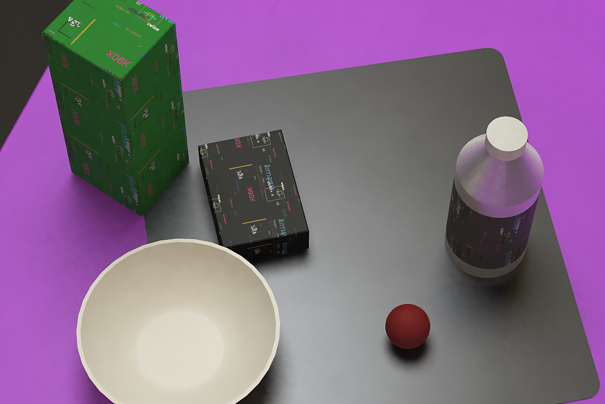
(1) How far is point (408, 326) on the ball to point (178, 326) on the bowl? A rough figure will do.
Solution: About 0.2 m apart.
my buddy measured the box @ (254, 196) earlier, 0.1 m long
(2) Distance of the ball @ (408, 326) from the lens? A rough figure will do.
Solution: The depth is 1.2 m.
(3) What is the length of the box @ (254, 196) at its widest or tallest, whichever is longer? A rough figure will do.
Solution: The stated value is 0.1 m.
